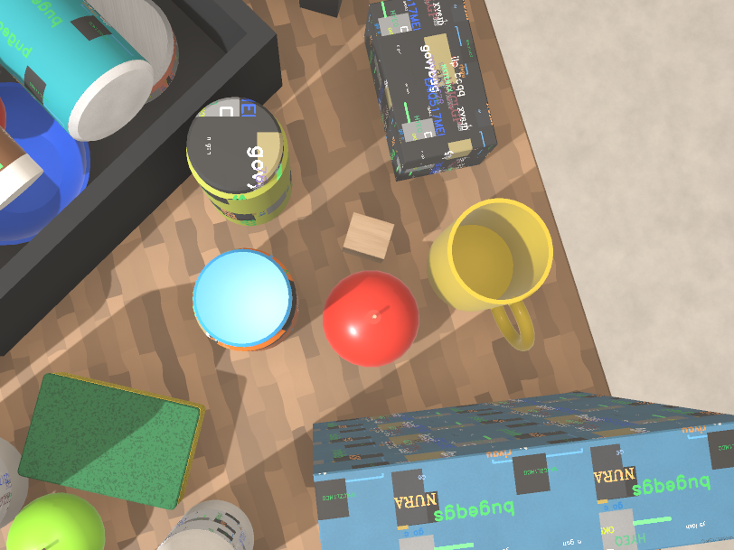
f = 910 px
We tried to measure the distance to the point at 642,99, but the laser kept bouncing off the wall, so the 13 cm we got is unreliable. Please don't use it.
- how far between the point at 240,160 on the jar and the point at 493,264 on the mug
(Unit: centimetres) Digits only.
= 24.2
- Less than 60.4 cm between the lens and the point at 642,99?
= No
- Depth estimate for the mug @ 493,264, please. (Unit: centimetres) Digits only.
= 71.7
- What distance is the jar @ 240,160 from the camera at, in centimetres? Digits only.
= 56.7
